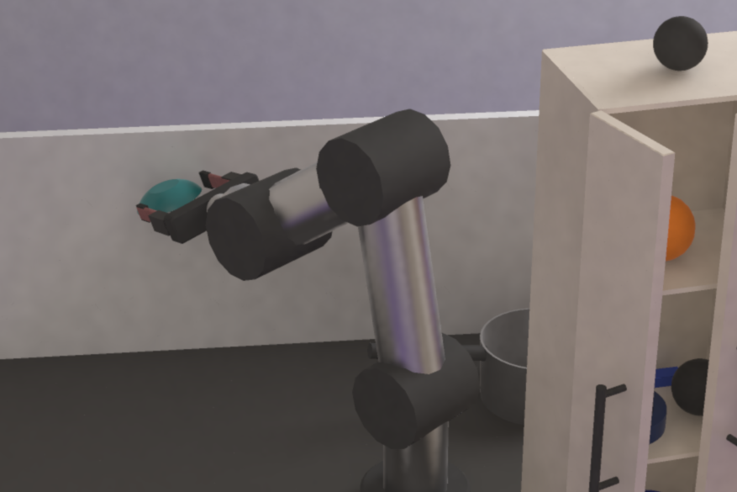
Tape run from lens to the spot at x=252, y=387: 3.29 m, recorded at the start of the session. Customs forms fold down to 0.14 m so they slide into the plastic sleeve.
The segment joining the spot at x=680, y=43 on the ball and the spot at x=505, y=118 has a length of 0.96 m.
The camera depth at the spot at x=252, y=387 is 3.29 m.
